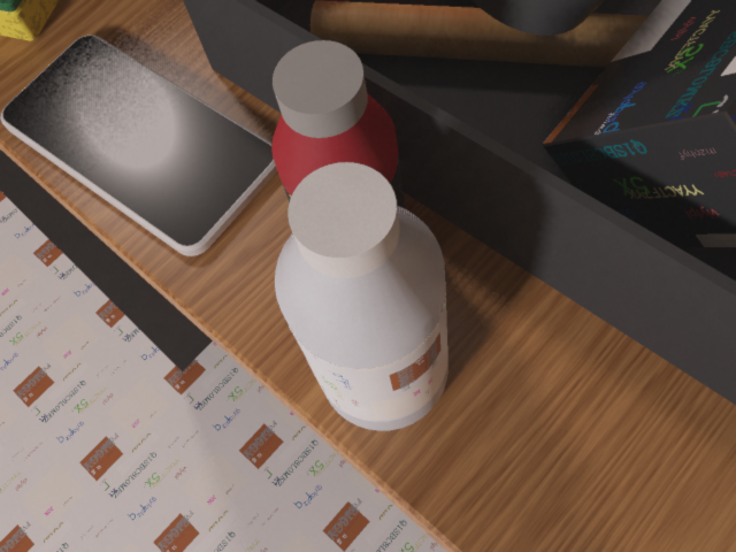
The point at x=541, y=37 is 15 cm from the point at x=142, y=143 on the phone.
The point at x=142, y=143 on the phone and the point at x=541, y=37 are 15 cm apart.
